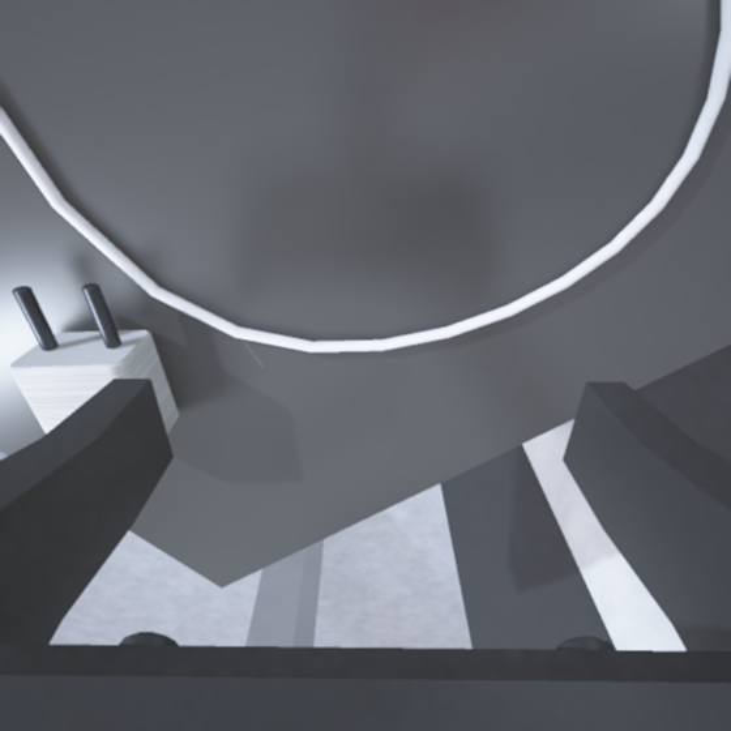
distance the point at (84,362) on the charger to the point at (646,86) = 0.159 m
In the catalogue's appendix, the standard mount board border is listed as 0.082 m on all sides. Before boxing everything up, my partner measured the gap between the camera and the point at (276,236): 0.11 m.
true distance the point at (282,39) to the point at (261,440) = 0.114 m
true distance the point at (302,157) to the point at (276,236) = 0.021 m
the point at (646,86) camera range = 0.092 m
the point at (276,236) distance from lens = 0.11 m
